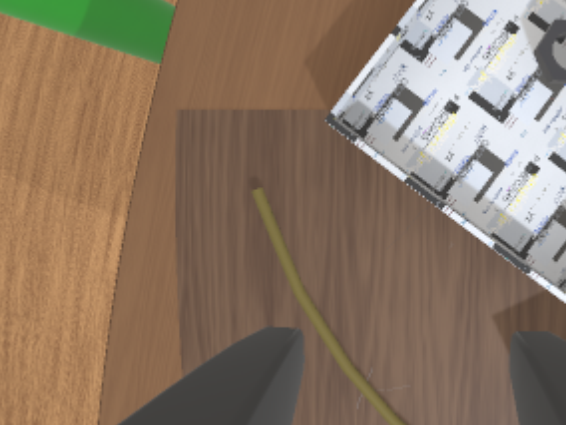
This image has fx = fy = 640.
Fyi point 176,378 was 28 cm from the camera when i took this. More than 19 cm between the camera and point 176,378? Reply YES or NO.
YES

